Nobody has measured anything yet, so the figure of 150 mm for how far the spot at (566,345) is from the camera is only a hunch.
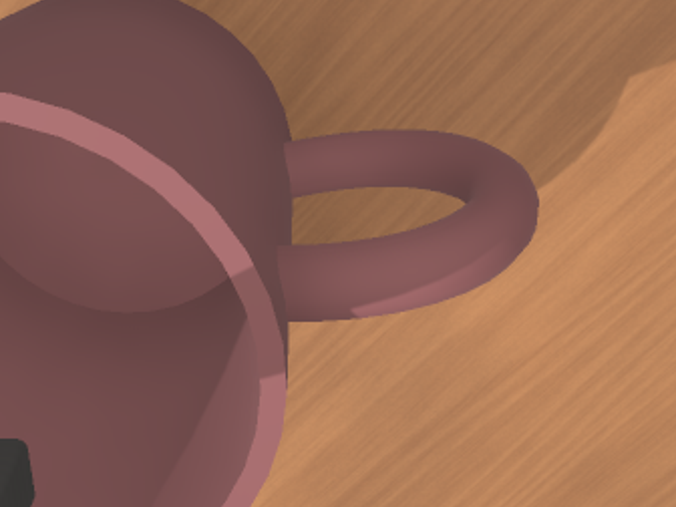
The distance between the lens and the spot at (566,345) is 202 mm.
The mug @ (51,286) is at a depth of 188 mm.
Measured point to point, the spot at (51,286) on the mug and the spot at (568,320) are 109 mm apart.
